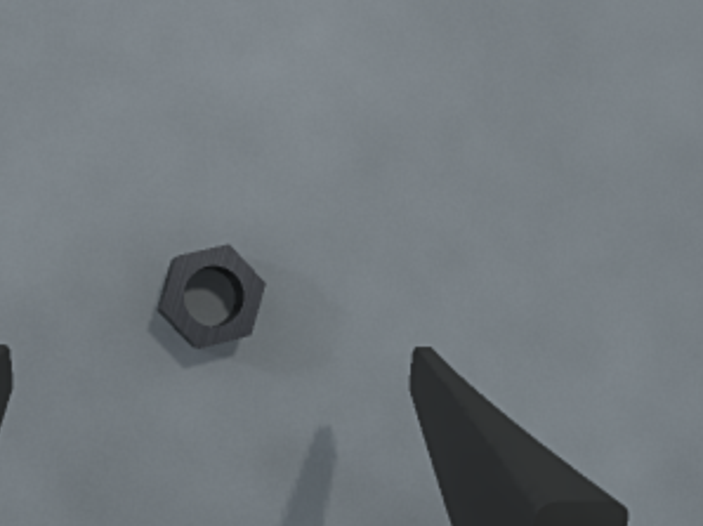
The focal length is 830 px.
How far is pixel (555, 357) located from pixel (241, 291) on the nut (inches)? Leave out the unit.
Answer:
3
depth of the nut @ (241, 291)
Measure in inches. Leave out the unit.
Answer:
6.7
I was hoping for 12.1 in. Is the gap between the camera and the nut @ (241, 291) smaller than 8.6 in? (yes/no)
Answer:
yes
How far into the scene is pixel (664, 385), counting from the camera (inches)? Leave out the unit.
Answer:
8.2
